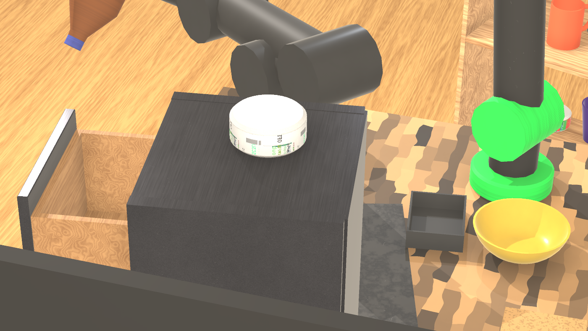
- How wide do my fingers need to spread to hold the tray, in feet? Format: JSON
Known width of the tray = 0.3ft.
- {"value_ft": 0.3}
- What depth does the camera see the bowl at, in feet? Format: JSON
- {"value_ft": 7.3}
